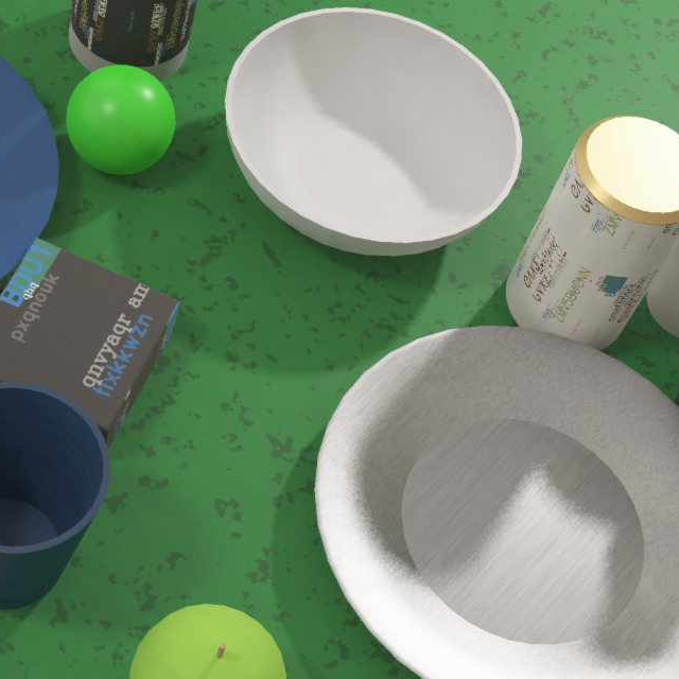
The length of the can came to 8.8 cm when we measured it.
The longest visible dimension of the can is 8.8 cm.
